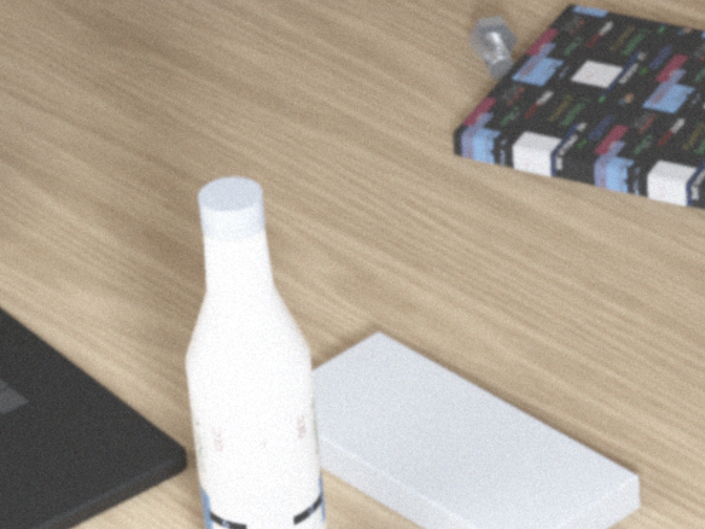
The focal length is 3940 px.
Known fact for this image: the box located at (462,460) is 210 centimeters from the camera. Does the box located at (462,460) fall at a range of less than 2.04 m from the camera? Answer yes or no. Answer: No
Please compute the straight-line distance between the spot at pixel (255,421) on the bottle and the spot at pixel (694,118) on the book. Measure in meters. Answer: 0.51
